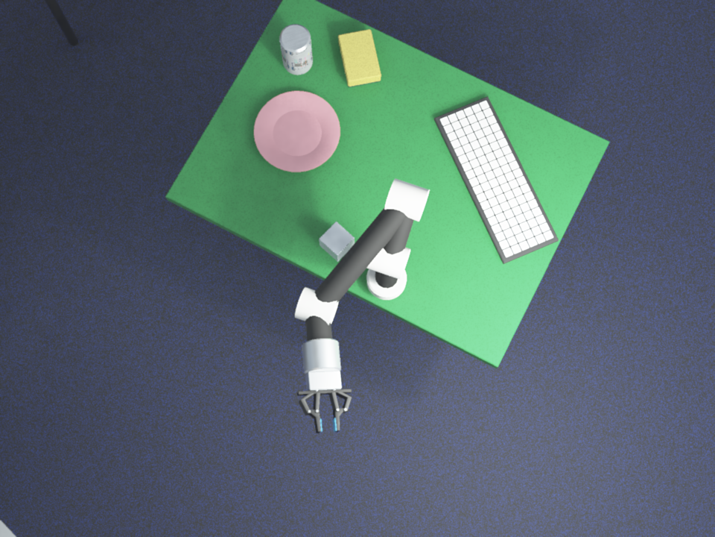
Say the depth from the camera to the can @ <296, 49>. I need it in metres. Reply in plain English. About 2.3 meters.
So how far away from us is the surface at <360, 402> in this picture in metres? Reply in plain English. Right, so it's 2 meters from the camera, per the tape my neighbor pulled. According to the information above, 2 meters.
